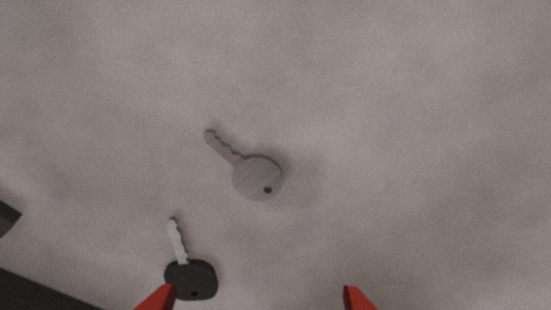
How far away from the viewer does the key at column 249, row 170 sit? about 15.9 cm
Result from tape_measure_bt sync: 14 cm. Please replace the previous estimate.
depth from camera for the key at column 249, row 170 14 cm
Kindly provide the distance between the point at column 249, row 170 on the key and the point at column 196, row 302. about 8.7 cm
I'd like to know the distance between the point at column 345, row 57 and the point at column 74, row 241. about 14.6 cm
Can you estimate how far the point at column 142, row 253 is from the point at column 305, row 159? about 9.1 cm
